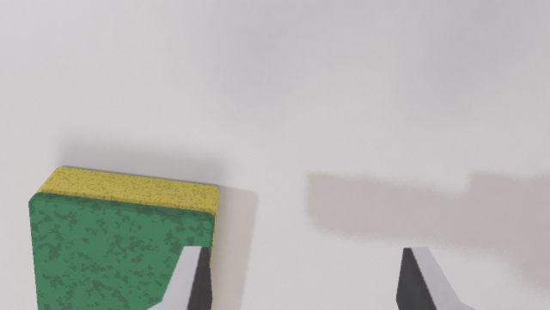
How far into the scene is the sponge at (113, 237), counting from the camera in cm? Around 19.2 centimetres
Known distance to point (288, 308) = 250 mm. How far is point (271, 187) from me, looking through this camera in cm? Around 21.6 centimetres
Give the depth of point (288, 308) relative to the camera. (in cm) 25 centimetres
